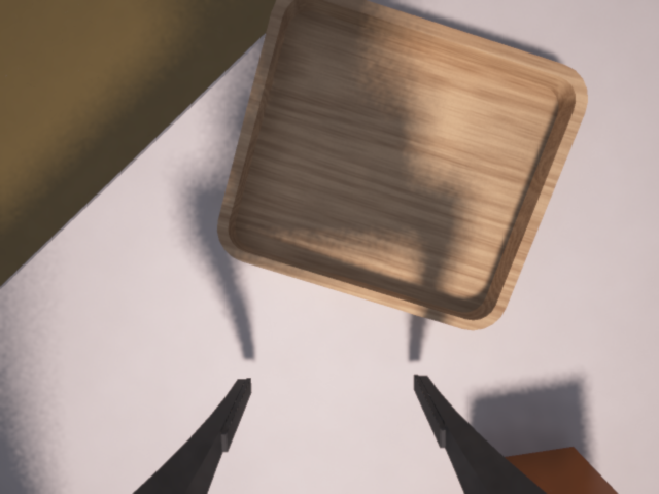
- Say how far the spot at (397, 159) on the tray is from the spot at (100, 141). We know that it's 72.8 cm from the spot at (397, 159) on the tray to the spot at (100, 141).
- 72.8 cm.
